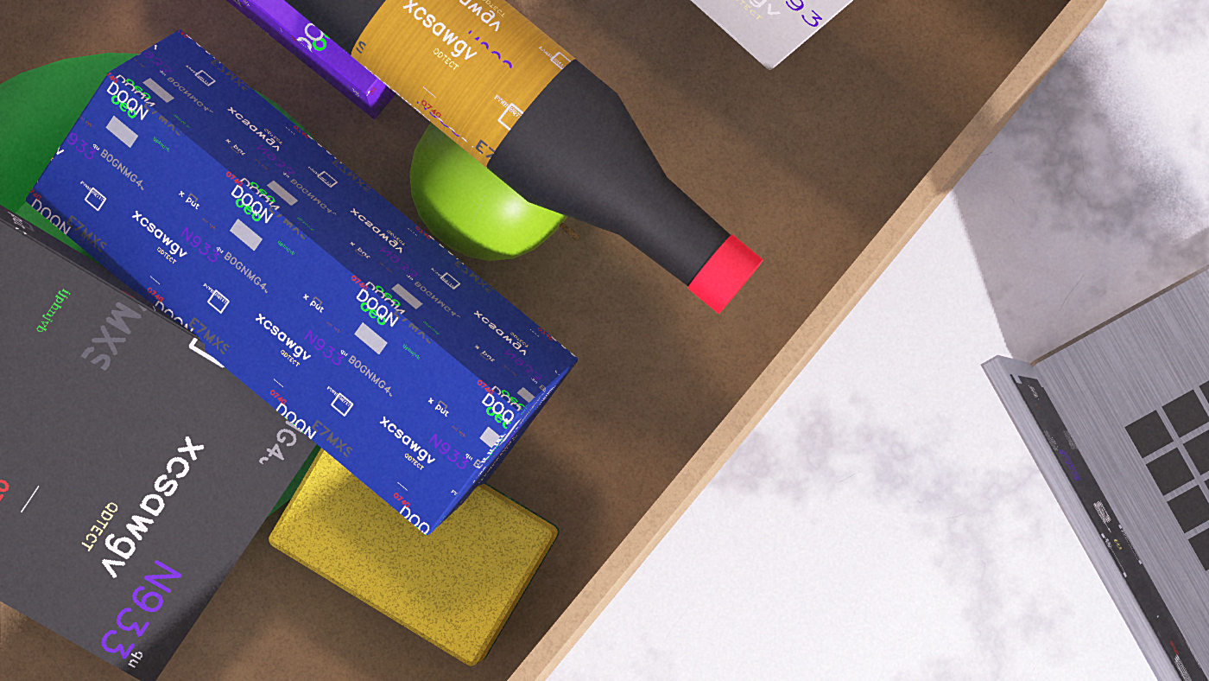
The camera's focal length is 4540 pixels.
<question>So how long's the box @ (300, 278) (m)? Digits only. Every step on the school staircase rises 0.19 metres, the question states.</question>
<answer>0.23</answer>
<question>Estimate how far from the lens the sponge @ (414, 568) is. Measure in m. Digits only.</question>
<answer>1.98</answer>
